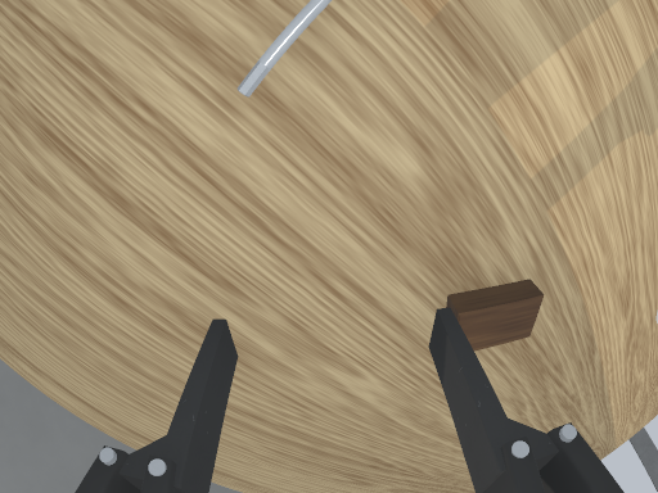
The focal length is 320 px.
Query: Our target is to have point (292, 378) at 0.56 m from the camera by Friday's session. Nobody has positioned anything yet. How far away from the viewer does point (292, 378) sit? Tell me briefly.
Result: Roughly 0.153 m.
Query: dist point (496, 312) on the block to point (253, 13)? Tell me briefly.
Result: Roughly 0.141 m.
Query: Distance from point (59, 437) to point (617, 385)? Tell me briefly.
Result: Around 0.634 m, point to point.
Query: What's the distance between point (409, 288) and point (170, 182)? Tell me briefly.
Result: Roughly 0.1 m.
